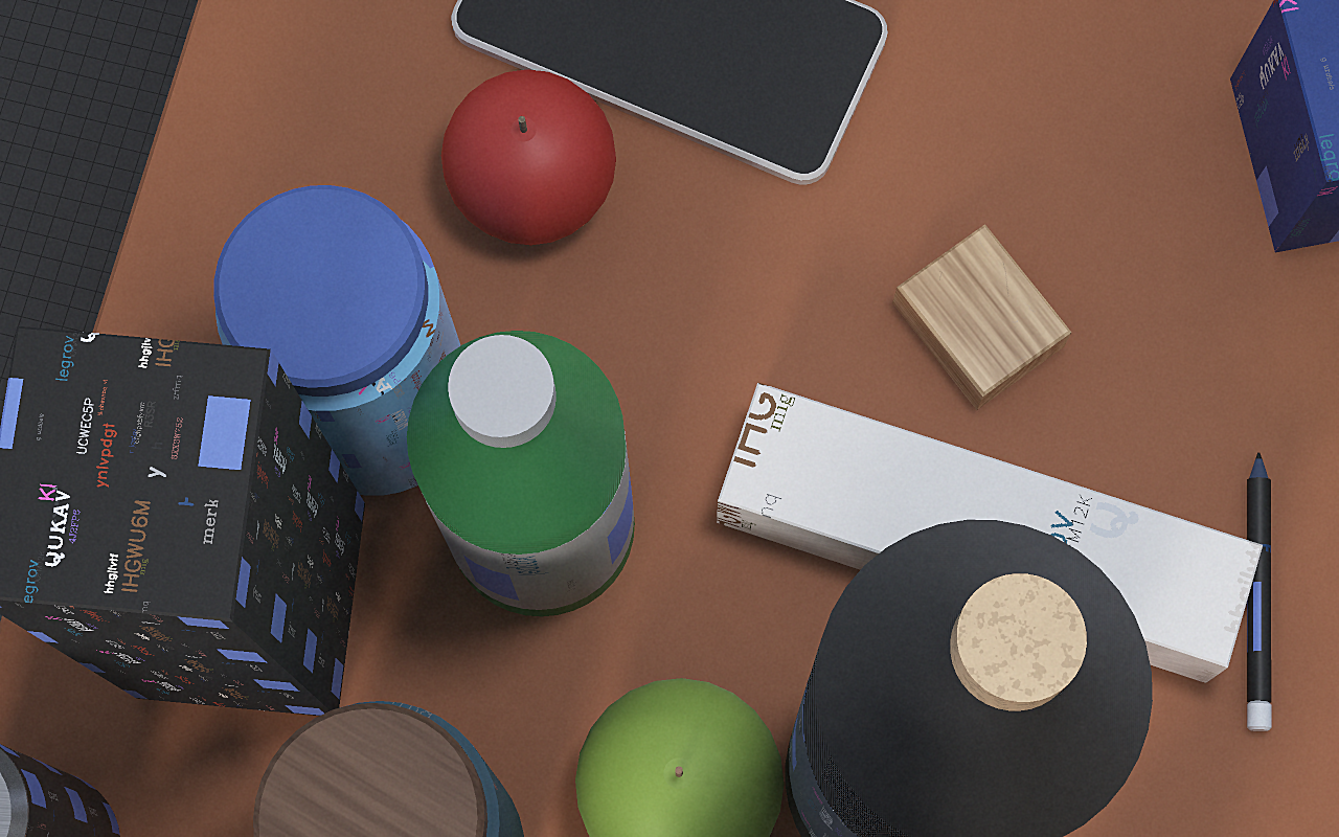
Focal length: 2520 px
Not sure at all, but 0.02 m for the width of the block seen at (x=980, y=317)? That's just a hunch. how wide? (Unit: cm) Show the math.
Depth ≈ 90.6 cm
Opposite edges: (932, 354), (1029, 278)
Size in pixels = √((1029 - 932)² + (354 - 278)²) = 123 px
Physical size = depth × size in pixels / focal length = 90.6 × 123 / 2520 = 4.4 cm
